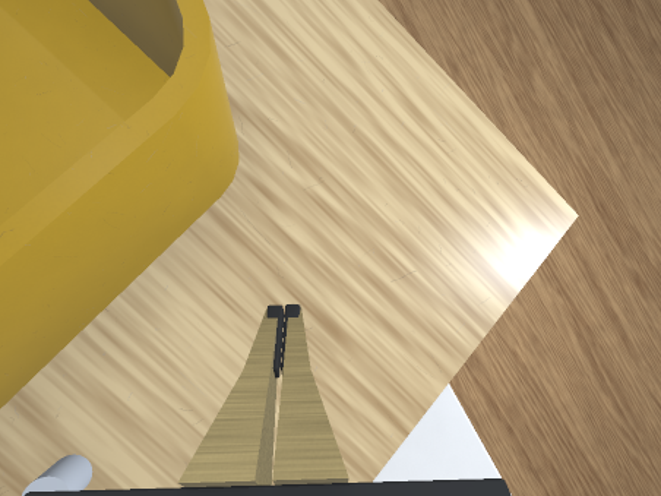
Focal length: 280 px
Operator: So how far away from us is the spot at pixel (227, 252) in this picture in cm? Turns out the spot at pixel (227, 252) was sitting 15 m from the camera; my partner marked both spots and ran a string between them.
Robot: That 15 m doesn't fit this picture. I'd estimate 15 cm.
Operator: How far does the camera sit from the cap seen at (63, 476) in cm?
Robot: 11.1 cm
